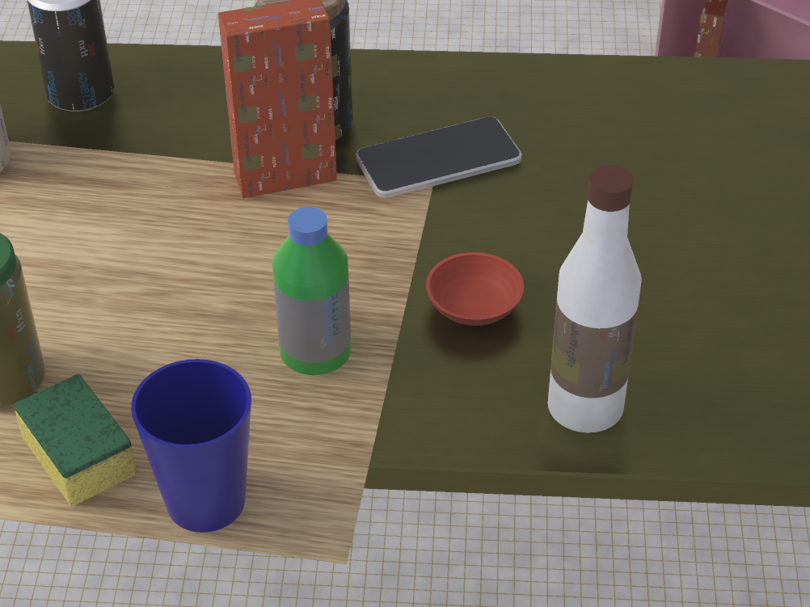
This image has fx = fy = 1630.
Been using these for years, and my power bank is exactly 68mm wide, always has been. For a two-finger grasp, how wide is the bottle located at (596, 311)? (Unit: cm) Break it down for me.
Distance ~ 118.4 cm
Opposite edges: (557, 294), (638, 302)
Size in pixels = sqrt((638 - 557)**2 + (302 - 294)**2) = 81 px
Physical size = distance * size in pixels / focal length = 118.4 * 81 / 1630 = 5.9 cm
